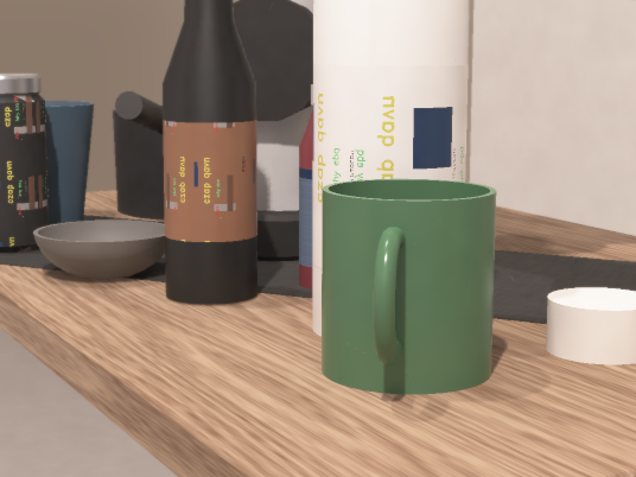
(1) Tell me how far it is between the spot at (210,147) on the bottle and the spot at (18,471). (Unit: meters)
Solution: 2.247 m
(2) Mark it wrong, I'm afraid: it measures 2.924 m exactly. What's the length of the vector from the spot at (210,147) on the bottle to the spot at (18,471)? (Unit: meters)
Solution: 2.924 m
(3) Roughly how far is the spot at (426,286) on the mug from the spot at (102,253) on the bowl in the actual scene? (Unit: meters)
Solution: 0.417 m
